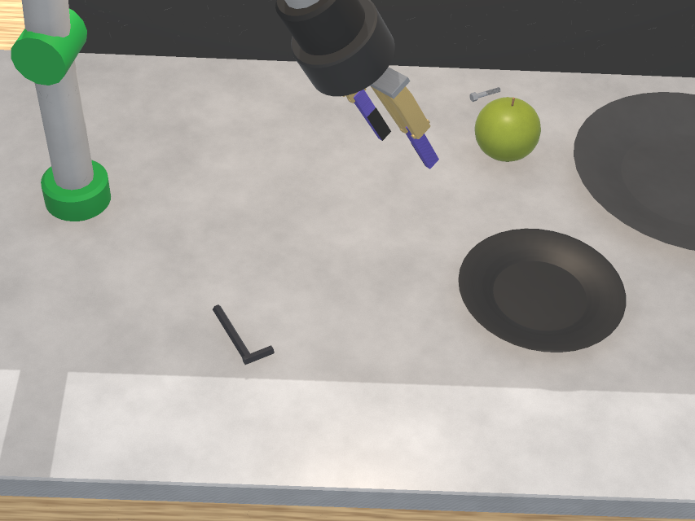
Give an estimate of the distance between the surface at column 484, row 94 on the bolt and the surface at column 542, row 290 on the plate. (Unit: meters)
0.311 m

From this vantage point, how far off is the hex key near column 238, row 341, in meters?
1.014 m

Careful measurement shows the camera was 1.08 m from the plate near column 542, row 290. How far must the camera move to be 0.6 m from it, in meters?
0.48 m

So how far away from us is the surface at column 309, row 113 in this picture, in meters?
1.262 m

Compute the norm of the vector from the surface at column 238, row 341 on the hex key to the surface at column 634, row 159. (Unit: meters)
0.507 m

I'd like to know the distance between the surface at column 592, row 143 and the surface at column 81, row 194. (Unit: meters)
0.559 m

